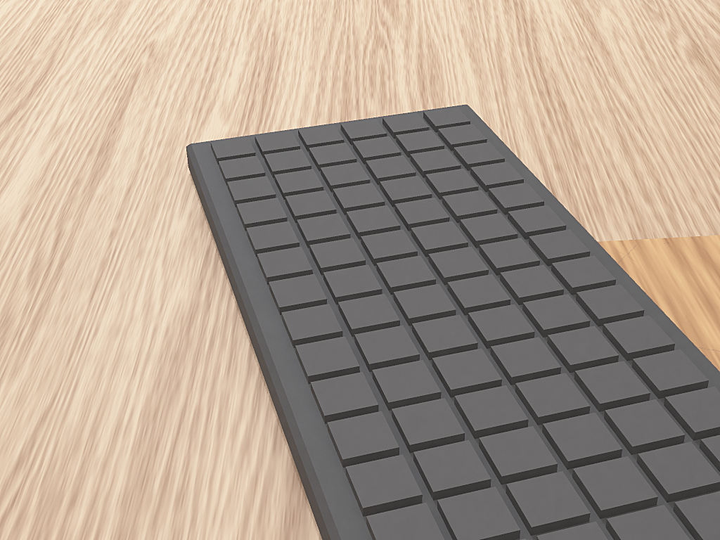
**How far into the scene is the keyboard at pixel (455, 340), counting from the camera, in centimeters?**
33.7

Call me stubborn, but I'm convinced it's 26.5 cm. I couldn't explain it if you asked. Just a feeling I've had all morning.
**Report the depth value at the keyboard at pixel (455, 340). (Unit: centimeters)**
33.7

